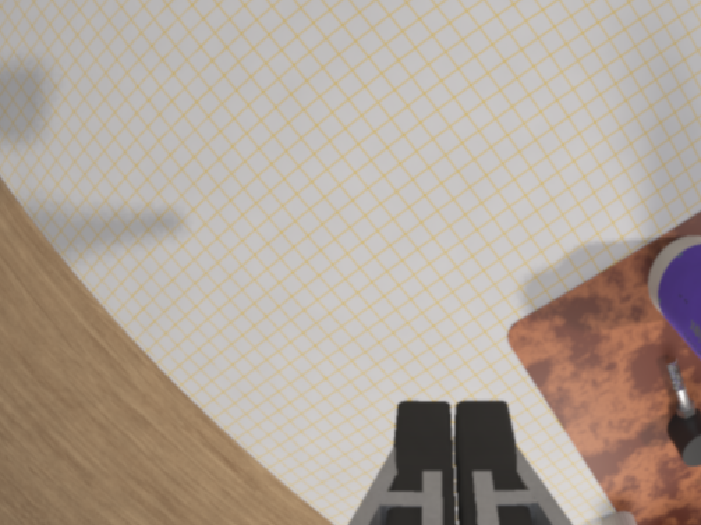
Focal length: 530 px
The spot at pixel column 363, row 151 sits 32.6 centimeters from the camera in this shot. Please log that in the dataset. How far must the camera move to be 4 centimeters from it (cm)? It works out to 28.6 centimeters.
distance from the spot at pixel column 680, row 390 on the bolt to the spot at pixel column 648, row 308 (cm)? 7.8 centimeters
